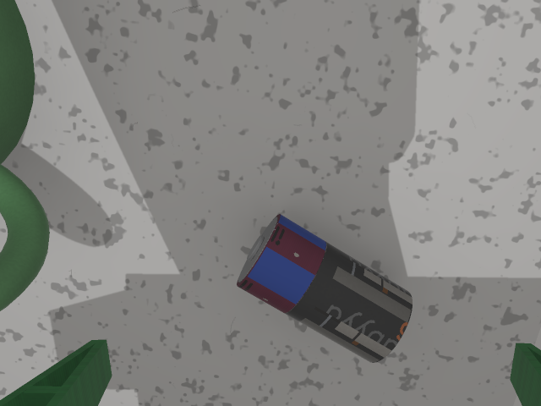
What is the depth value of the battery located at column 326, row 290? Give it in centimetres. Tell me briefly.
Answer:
Around 15.2 cm.
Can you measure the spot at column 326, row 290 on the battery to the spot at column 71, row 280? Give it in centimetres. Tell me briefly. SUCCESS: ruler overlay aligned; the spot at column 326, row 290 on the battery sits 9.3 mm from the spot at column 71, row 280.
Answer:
Roughly 9.3 cm. The 9.3 mm figure must have the wrong number or unit.
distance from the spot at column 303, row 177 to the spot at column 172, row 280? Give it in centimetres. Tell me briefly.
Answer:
Somewhere around 5.9 cm.
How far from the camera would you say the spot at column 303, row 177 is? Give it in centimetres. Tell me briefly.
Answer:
Roughly 16.8 cm from the viewpoint.
